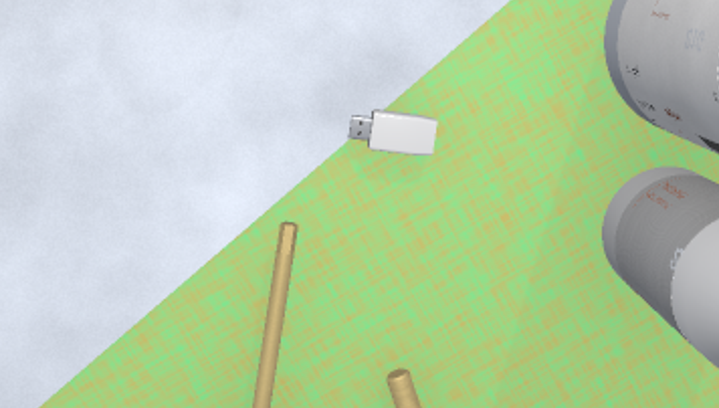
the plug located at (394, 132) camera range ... 346 mm
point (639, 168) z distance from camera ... 364 mm
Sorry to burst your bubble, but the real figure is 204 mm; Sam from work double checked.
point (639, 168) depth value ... 204 mm
